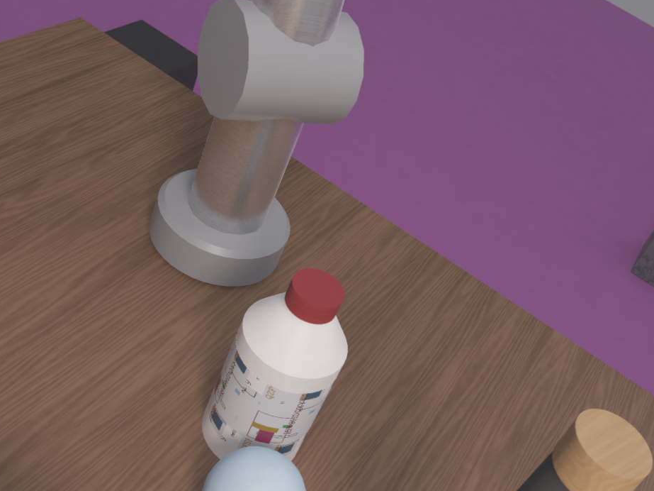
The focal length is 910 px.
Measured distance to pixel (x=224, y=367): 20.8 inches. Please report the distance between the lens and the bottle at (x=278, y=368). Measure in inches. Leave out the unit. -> 19.3
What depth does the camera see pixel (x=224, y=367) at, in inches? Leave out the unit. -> 20.8
